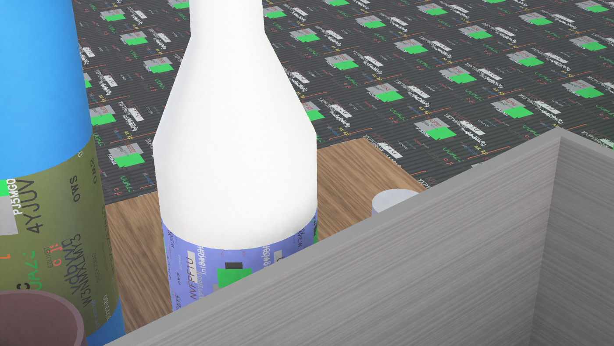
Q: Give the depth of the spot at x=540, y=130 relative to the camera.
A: 83.6 in
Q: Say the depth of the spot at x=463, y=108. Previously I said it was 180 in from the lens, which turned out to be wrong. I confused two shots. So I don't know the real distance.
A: 87.9 in
